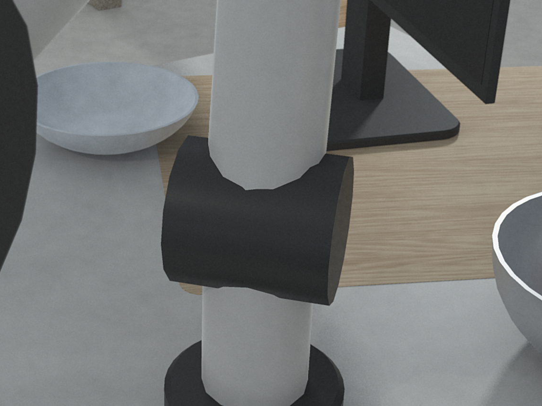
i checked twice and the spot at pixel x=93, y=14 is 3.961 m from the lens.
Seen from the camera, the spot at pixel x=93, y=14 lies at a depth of 3.961 m.
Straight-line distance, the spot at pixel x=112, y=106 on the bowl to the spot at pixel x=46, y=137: 0.117 m.
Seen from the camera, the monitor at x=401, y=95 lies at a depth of 1.096 m.
